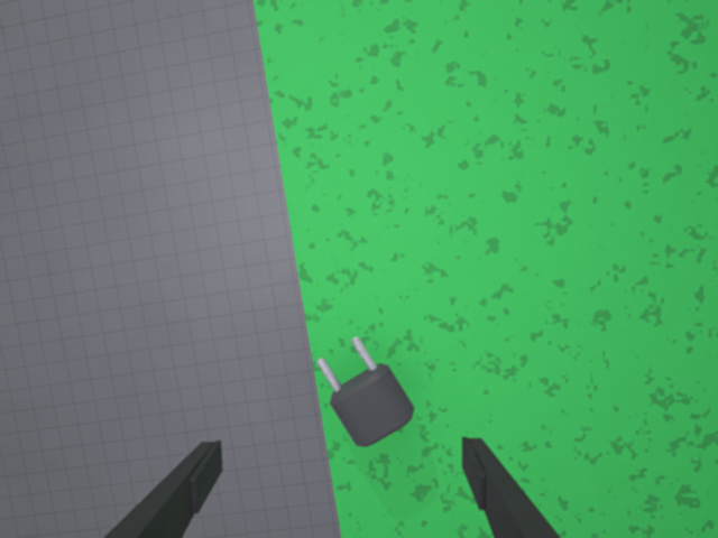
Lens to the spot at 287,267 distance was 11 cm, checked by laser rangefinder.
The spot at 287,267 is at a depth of 11 cm.
